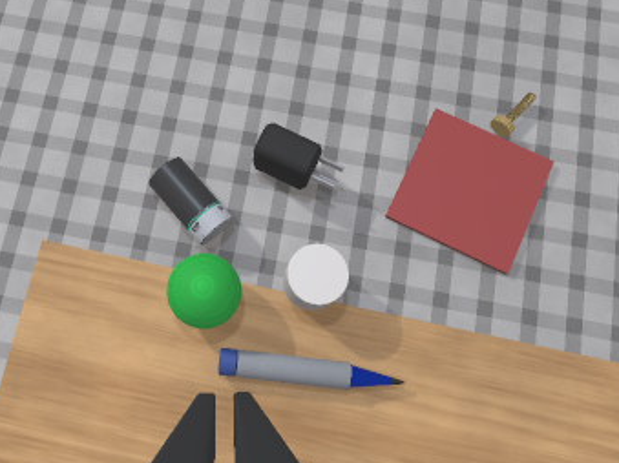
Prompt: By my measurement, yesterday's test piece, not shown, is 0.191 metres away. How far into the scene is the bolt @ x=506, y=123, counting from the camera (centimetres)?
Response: Seen from the camera, the bolt @ x=506, y=123 lies at a depth of 41.5 cm.

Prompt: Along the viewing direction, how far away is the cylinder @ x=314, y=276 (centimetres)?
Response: Relative to the camera, the cylinder @ x=314, y=276 sits at a depth of 35.8 cm.

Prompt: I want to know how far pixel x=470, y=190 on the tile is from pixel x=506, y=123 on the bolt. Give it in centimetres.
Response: The direct distance between pixel x=470, y=190 on the tile and pixel x=506, y=123 on the bolt works out to 4.8 cm.

